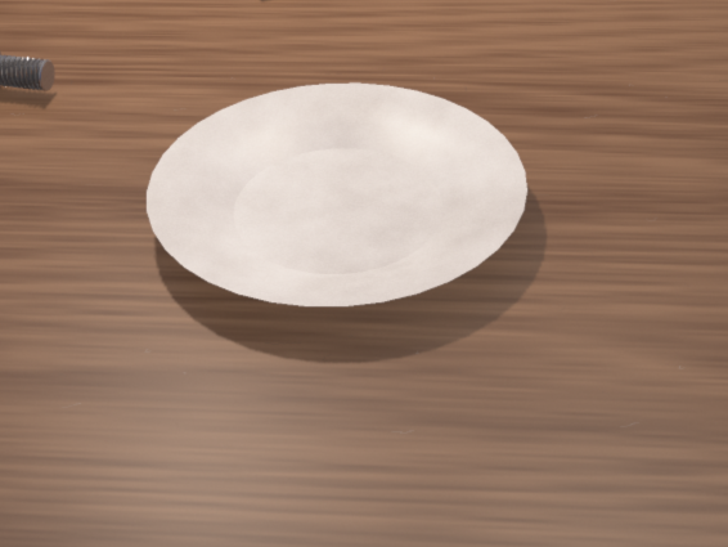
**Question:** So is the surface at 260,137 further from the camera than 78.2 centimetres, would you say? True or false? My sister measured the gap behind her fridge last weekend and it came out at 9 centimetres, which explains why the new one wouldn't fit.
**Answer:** False

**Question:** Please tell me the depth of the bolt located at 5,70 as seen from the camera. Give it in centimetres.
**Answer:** 59.8 centimetres

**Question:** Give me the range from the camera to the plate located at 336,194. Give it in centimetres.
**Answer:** 53 centimetres

